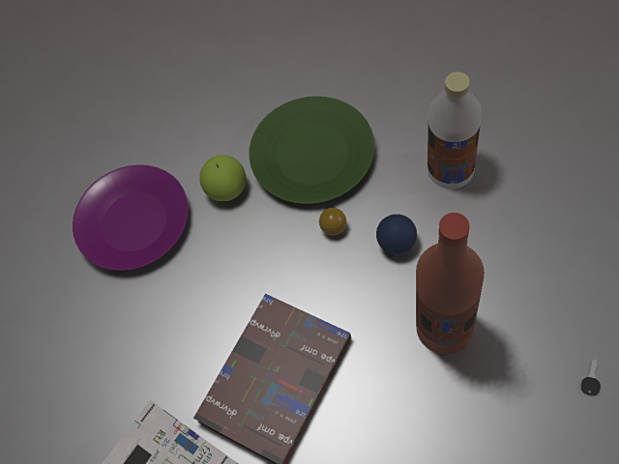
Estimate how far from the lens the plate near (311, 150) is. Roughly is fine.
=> 119 centimetres.
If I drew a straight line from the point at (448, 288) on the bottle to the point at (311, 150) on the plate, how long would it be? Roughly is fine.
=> 42 centimetres.
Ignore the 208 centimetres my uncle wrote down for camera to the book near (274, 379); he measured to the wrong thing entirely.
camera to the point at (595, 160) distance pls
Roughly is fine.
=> 112 centimetres.
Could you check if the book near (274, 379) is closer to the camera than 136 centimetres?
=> Yep.
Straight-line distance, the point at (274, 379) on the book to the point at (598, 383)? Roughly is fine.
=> 41 centimetres.
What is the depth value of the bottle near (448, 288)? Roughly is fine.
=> 84 centimetres.
